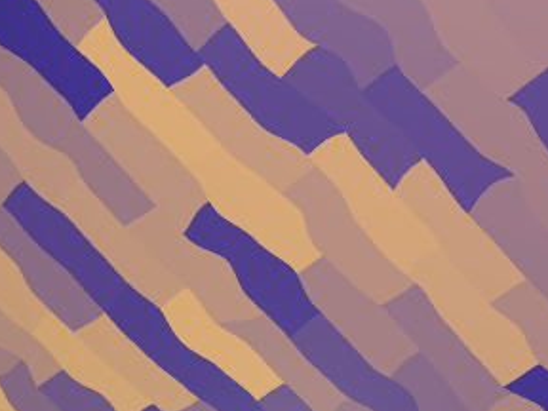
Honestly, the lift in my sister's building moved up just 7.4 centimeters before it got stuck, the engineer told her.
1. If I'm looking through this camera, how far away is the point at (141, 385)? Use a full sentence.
Seen from the camera, the point at (141, 385) lies at a depth of 45.4 centimeters.
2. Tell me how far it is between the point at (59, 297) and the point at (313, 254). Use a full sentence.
In the real scene, the point at (59, 297) and the point at (313, 254) are separated by 10.3 centimeters, point to point.
